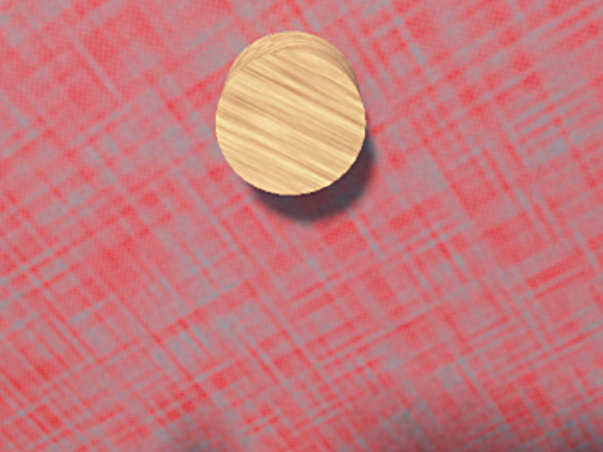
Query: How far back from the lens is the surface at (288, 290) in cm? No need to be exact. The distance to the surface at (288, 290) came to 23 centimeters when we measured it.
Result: Measured from the camera, the surface at (288, 290) is 23 centimeters away.
